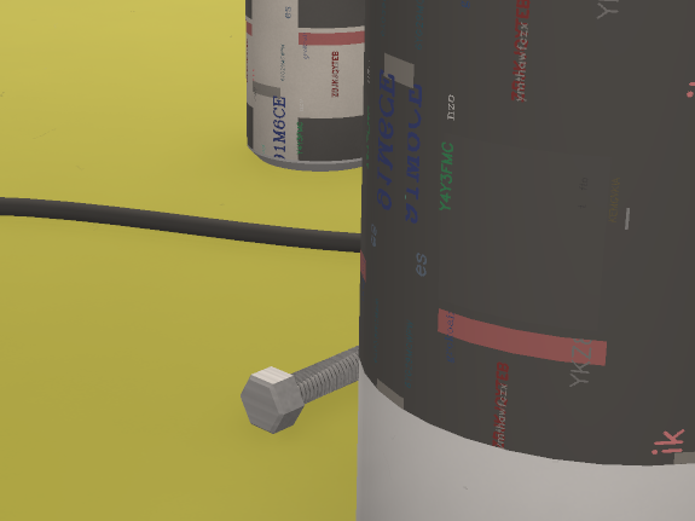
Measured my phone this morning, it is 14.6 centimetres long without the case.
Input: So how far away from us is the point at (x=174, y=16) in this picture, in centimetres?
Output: Seen from the camera, the point at (x=174, y=16) lies at a depth of 79.5 centimetres.
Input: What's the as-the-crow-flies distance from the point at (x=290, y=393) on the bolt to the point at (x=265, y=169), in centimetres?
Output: Going straight from the point at (x=290, y=393) on the bolt to the point at (x=265, y=169) covers 20.7 centimetres.
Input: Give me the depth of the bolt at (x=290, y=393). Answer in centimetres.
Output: The bolt at (x=290, y=393) sits 33 centimetres from the camera.
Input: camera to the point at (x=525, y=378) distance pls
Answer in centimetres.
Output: The point at (x=525, y=378) is at a depth of 23.5 centimetres.
